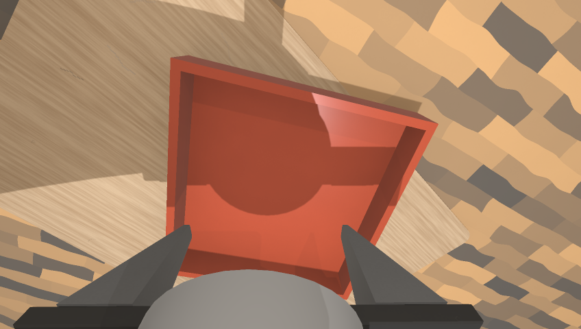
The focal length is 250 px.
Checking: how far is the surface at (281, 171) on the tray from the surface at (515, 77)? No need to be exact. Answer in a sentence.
I'd say 14 cm.

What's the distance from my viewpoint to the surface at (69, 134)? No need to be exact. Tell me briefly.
Roughly 14 cm from the viewpoint.

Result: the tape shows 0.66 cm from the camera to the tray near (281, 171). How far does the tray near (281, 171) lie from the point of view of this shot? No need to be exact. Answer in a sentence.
About 15 cm, going by the photo. Is 0.66 cm a typo?

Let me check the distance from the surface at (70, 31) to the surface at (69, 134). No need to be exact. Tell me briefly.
Around 6 cm, point to point.

